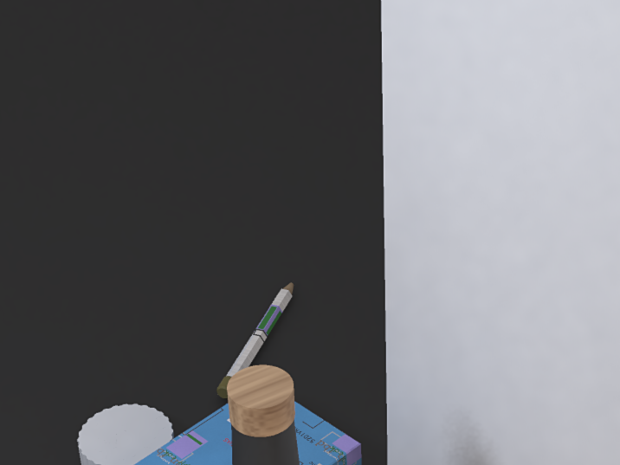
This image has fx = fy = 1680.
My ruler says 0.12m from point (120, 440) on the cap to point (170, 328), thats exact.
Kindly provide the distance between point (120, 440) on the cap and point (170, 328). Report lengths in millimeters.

120 millimeters

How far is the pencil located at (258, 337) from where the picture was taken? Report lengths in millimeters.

around 997 millimeters

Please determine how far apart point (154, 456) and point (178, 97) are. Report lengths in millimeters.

around 423 millimeters

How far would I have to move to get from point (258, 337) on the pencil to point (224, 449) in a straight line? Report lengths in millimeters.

around 126 millimeters

